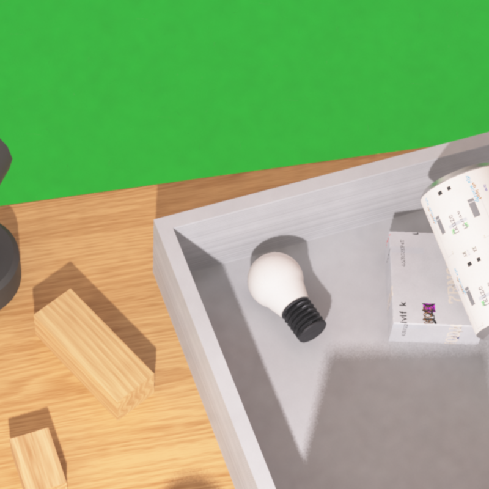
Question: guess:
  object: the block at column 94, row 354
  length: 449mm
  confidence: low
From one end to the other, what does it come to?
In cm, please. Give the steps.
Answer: Distance ≈ 117.9 cm
Edge pixels: (47, 304), (140, 402)
Size in the image = √((140 − 47)² + (402 − 304)²) = 135 px
Focal length ≈ 1560 px
True size = distance × size in the image ÷ focal length = 117.9 × 135 ÷ 1560 = 10.2 cm
